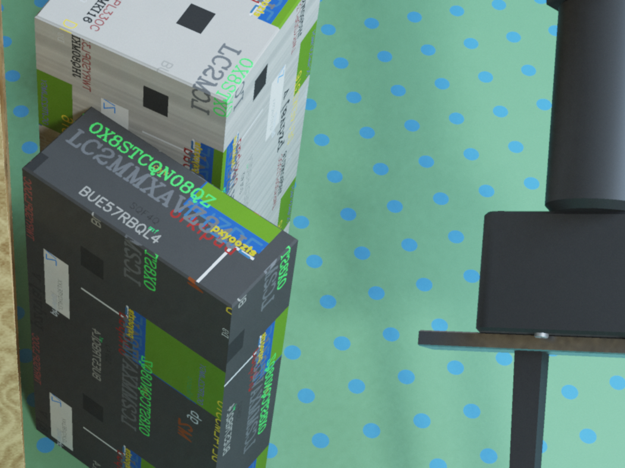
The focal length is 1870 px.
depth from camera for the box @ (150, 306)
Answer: 66.2 cm
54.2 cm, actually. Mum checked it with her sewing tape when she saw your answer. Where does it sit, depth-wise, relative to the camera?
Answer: 54.2 cm
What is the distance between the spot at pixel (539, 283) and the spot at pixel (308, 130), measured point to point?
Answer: 21.7 cm
